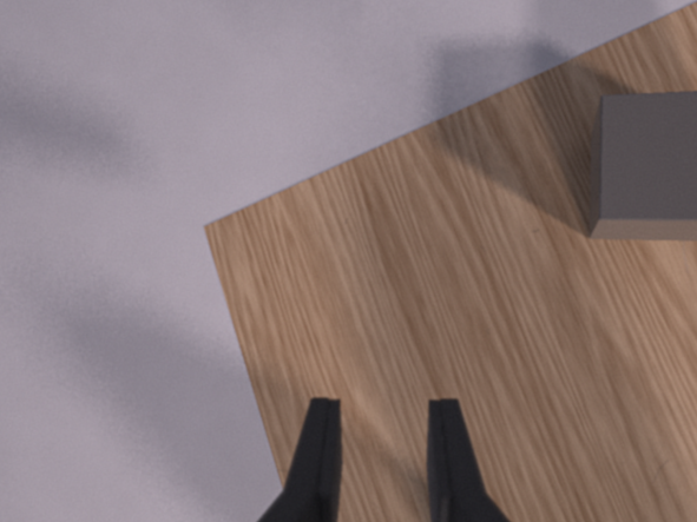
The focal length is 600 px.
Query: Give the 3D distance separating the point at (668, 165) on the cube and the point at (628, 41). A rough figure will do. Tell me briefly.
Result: That's roughly 7cm.
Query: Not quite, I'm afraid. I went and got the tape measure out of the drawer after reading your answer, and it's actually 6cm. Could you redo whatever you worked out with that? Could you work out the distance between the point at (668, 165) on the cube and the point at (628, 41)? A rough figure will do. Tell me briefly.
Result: Straight line: 6cm.
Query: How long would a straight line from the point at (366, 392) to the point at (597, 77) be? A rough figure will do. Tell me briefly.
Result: I get 13cm.
